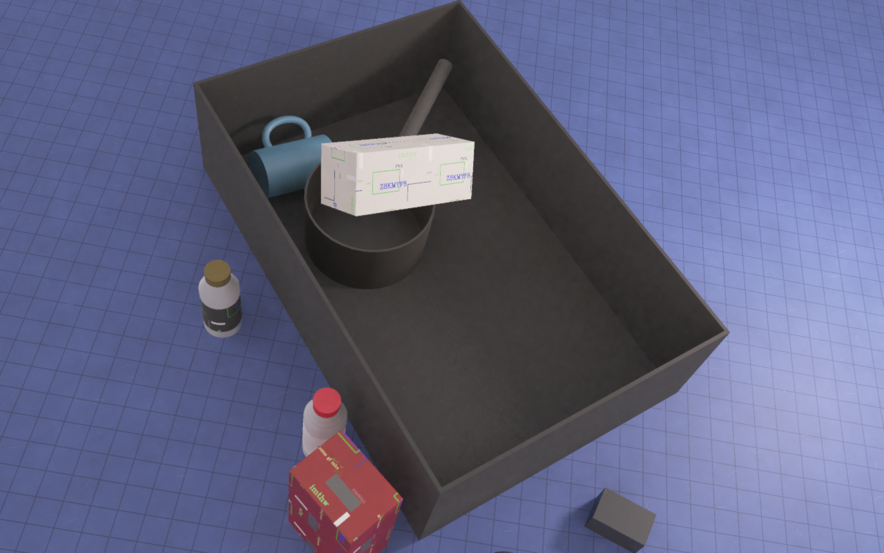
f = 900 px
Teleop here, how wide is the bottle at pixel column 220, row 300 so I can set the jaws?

4.6 cm

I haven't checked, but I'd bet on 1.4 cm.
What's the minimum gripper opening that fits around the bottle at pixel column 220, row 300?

4.6 cm

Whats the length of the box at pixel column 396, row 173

19.3 cm

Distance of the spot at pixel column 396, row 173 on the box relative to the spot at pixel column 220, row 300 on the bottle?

25.6 cm

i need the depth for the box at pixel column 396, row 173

104.8 cm

